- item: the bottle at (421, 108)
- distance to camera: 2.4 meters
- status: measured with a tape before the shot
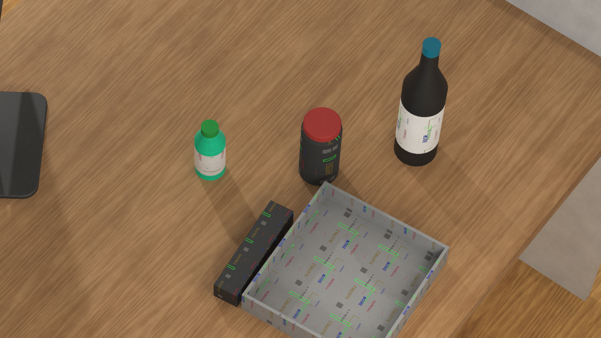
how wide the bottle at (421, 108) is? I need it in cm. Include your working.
Depth ≈ 240.0 cm (given)
Opposite edges: (400, 97), (444, 105)
Apparent span = √((444 - 400)² + (105 - 97)²) = 45 px
Focal length ≈ 1790 px
True span = depth · apparent span / focal length = 240.0 · 45 / 1790 = 6.0 cm
